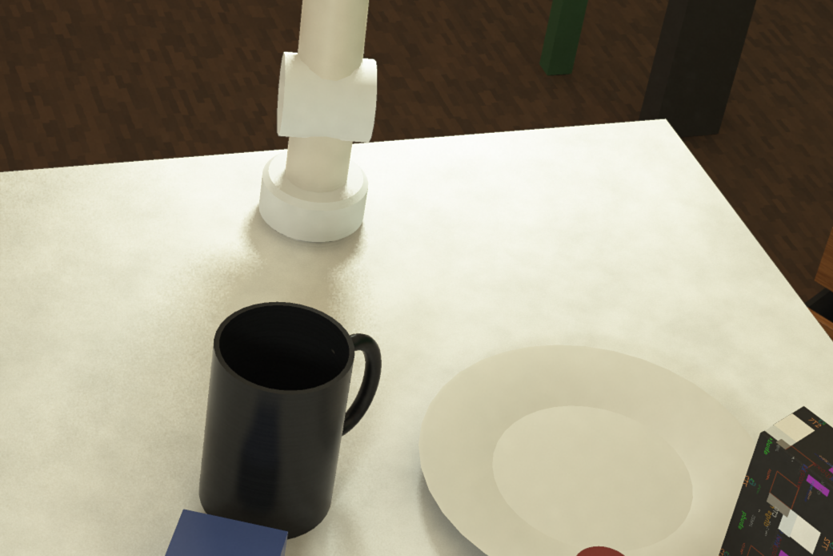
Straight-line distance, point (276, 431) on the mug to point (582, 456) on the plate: 23cm.
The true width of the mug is 7.8cm.
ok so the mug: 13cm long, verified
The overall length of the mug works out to 13cm.
